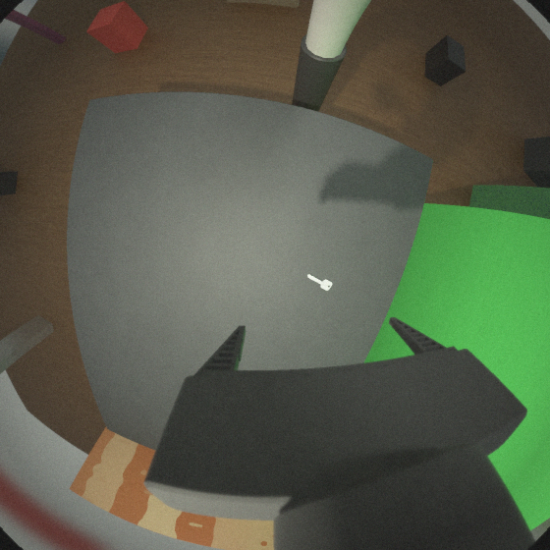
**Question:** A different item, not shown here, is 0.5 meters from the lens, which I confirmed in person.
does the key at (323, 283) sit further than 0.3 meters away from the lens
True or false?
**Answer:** true

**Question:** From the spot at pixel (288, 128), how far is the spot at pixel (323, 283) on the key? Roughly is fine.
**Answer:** 0.3 meters

